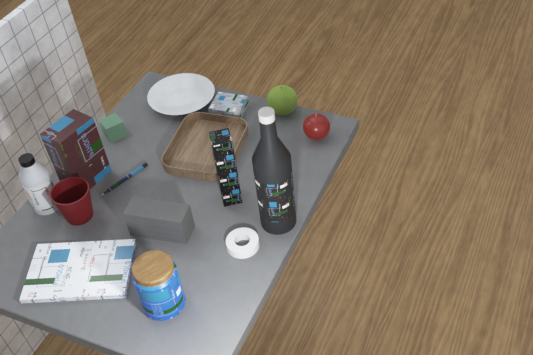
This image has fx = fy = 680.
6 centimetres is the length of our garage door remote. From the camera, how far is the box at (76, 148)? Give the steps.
True span ~ 11.2 cm
Endpoints: (51, 162), (101, 140)
Span in pixels = sqrt((101 - 51)**2 + (162 - 140)**2) = 55 px
Distance from the camera = focal length * true span / span in pixels = 680 * 11.2 / 55 = 138.5 cm
